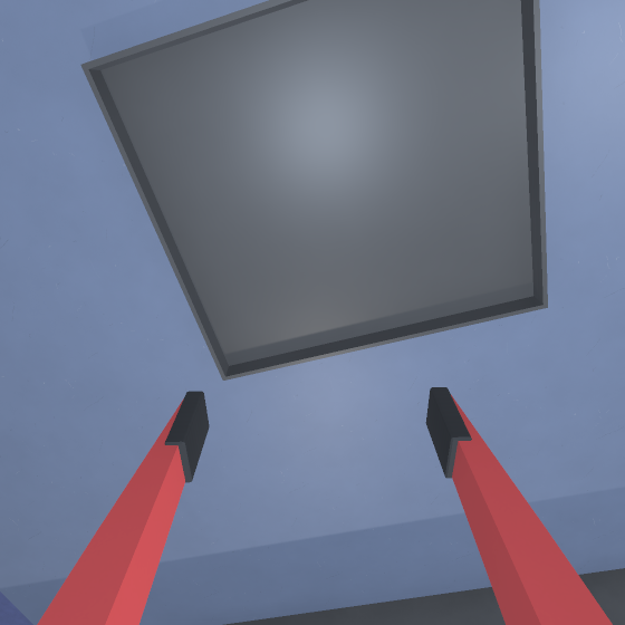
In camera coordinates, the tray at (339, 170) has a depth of 35.8 centimetres.
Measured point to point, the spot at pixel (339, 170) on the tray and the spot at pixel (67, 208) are 24.1 centimetres apart.
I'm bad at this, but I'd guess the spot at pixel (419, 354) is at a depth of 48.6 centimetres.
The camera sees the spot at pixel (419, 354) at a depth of 44.3 centimetres.
